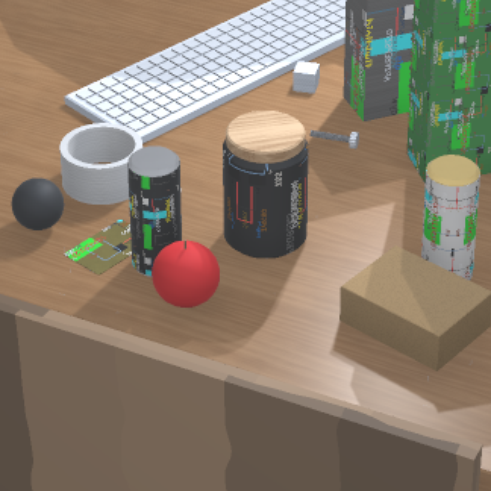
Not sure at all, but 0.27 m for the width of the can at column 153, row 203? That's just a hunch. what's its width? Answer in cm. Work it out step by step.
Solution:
Depth: about 188.2 cm
Endpoints: (131, 212), (180, 210)
Size in pixels = sqrt((180 - 131)^2 + (212 - 210)^2) = 49 px
Focal length: about 1850 px
Real size = depth * size in pixels / focal length = 188.2 * 49 / 1850 = 5.0 cm
